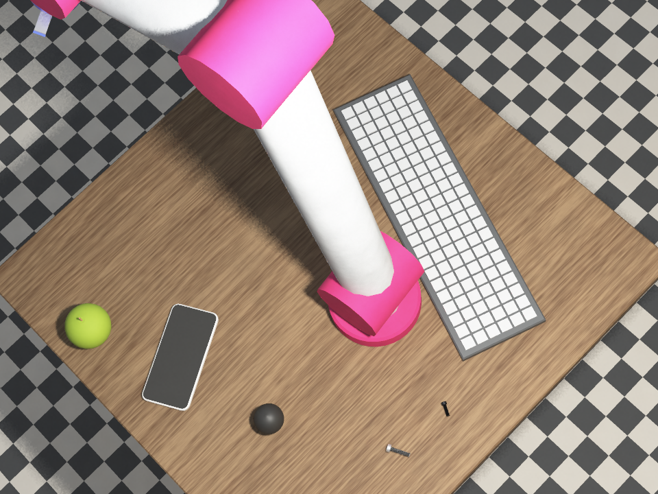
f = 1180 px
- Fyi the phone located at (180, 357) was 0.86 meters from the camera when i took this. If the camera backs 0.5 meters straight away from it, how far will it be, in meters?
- 1.36 meters
